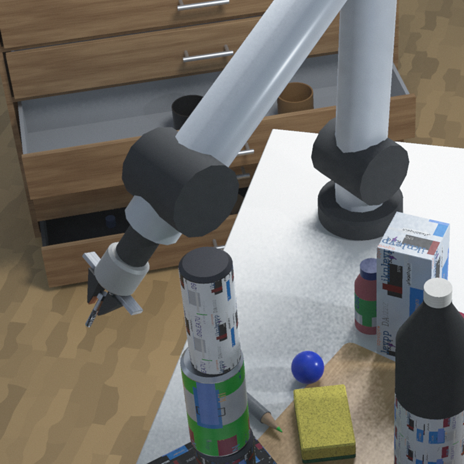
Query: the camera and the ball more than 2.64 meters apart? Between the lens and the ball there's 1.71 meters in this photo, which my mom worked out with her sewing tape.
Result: no
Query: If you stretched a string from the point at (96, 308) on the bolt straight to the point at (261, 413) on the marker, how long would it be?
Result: around 0.25 meters
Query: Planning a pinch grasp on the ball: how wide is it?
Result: around 0.04 meters
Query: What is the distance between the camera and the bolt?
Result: around 1.71 meters
